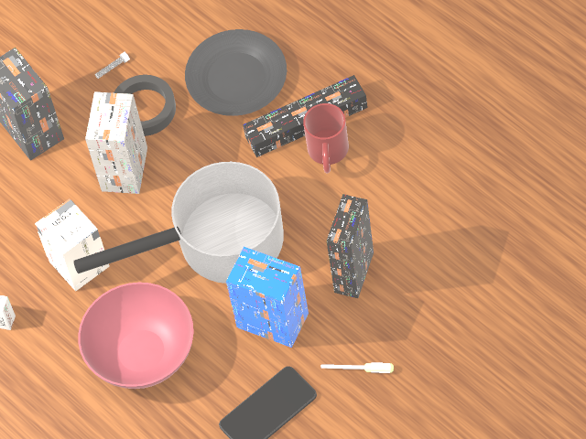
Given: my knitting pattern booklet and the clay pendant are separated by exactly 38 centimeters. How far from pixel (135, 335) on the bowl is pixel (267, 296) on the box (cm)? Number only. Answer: 27
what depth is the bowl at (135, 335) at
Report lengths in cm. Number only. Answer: 380
